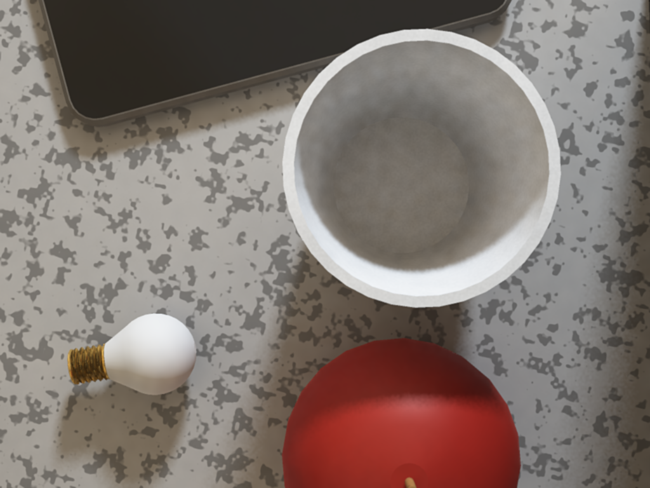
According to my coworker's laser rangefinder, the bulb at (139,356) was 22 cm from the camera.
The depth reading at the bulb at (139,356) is 22 cm.
